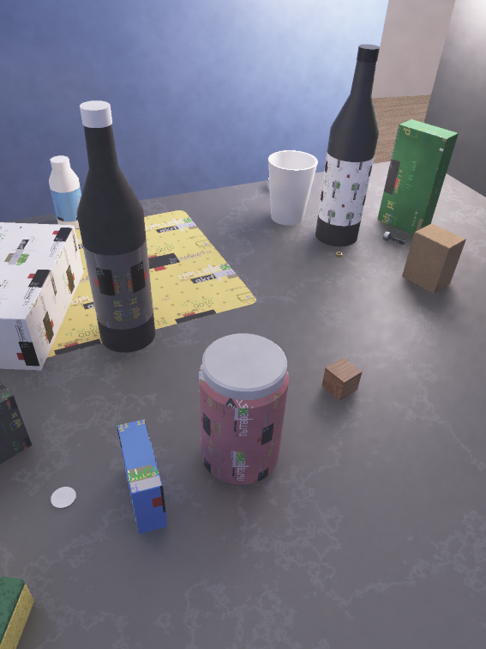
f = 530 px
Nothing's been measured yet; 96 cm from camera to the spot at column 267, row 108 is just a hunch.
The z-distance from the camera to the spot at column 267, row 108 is 132.9 cm.
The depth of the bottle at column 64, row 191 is 91.3 cm.
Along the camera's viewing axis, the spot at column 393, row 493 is 55 cm out.
